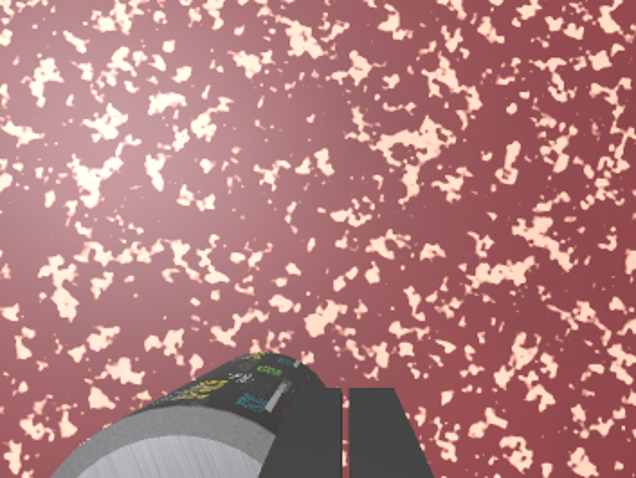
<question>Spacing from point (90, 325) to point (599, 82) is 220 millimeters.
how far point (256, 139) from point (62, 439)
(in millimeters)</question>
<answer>~135 millimeters.</answer>
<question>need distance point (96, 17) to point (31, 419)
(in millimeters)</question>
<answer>~156 millimeters.</answer>
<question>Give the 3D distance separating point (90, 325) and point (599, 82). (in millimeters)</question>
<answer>220 millimeters.</answer>
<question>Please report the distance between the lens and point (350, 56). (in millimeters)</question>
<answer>~252 millimeters.</answer>
